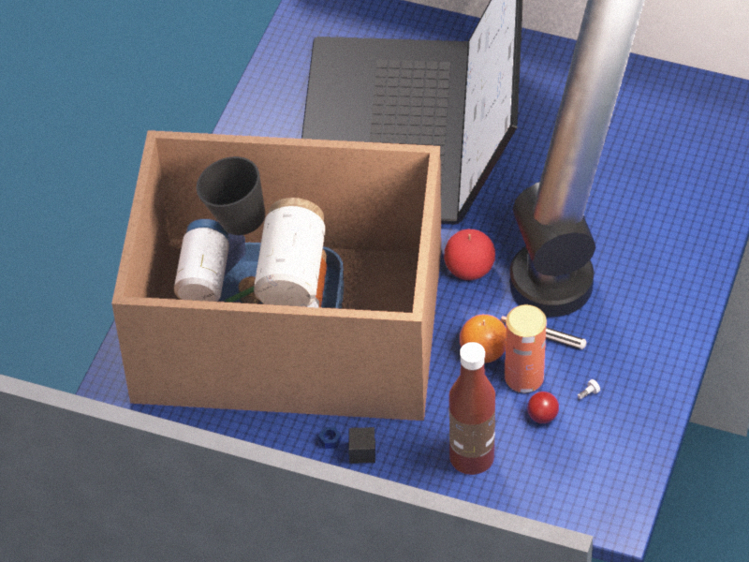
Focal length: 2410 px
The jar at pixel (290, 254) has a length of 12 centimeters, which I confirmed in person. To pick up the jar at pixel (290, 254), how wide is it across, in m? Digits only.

0.06

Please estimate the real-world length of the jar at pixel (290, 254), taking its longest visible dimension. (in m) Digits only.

0.12

